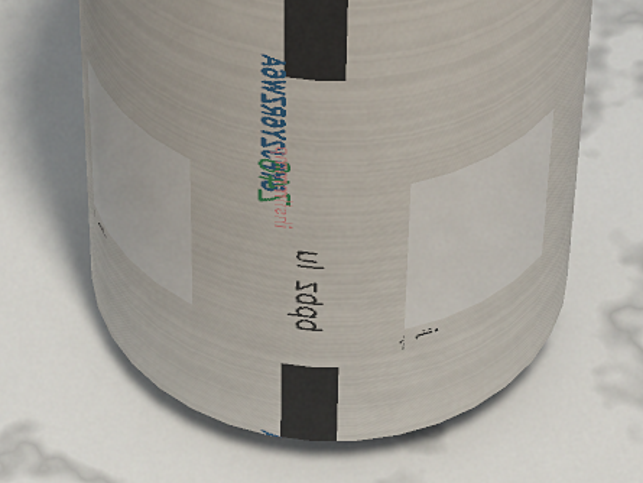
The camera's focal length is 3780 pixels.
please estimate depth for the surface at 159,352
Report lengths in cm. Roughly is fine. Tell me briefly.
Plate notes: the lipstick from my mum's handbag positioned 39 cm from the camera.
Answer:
Around 58 cm.
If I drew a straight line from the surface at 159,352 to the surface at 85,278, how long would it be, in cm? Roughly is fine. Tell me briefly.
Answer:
Estimated: 4 cm.
